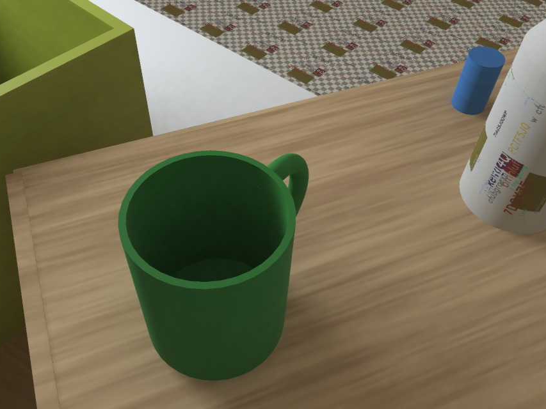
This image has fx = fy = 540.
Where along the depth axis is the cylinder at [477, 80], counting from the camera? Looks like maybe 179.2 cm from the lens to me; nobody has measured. 36.9 cm
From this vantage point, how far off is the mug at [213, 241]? 28.6 cm
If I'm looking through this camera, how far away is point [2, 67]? 60.2 cm
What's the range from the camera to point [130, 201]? 22 cm
